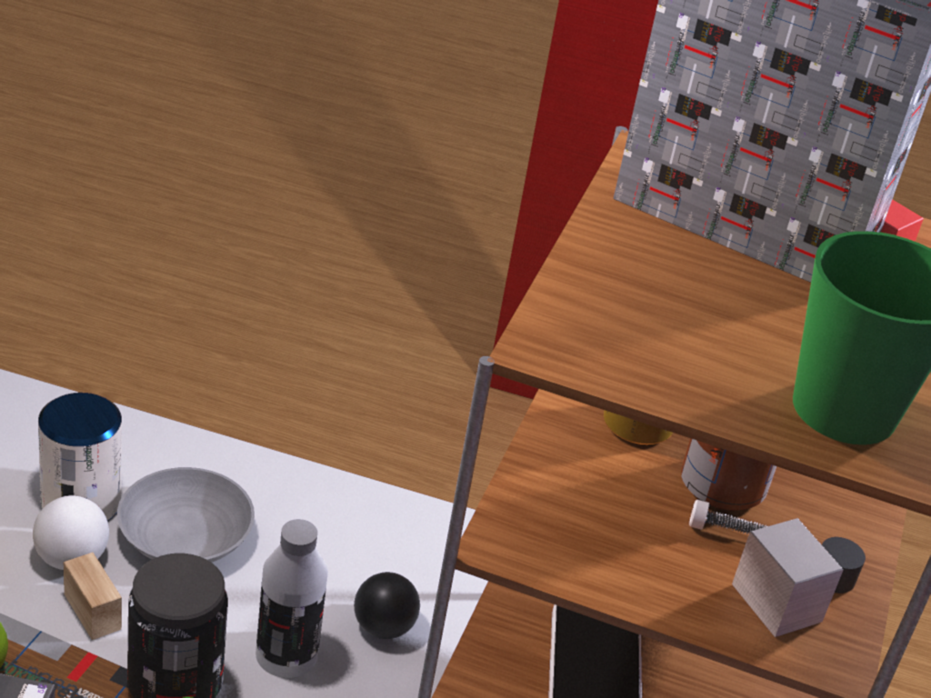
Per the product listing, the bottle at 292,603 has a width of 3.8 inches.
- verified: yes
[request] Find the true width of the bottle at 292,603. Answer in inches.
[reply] 3.8 inches.
